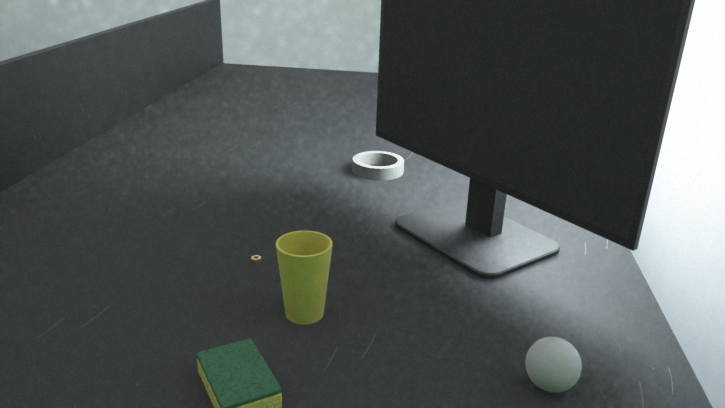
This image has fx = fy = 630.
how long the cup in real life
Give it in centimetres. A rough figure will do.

11 cm

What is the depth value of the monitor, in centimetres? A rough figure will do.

85 cm

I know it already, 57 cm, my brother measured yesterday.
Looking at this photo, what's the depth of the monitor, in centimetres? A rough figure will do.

57 cm

